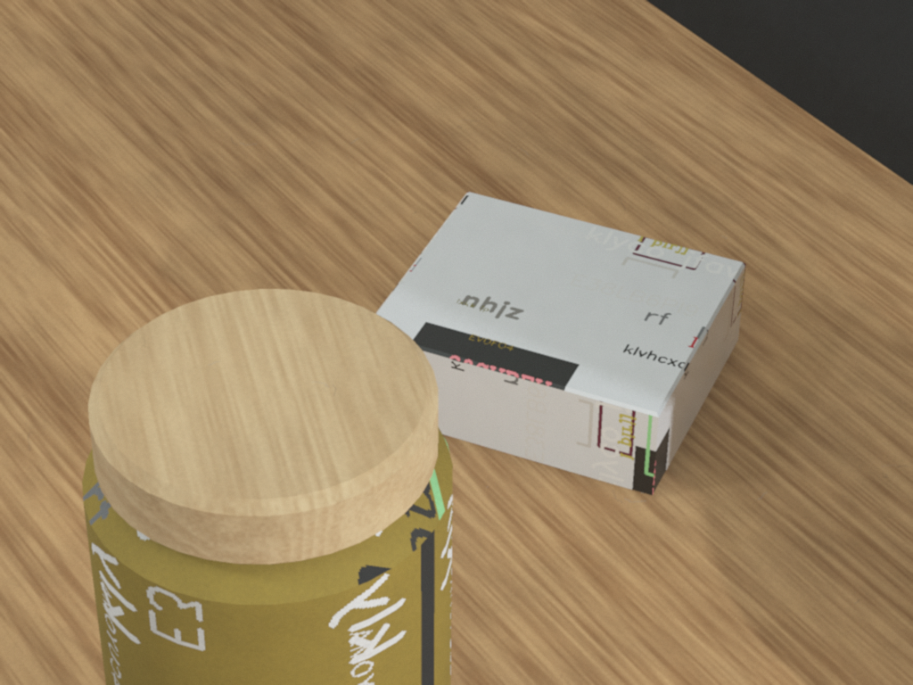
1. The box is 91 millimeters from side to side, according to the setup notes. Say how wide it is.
91 millimeters.
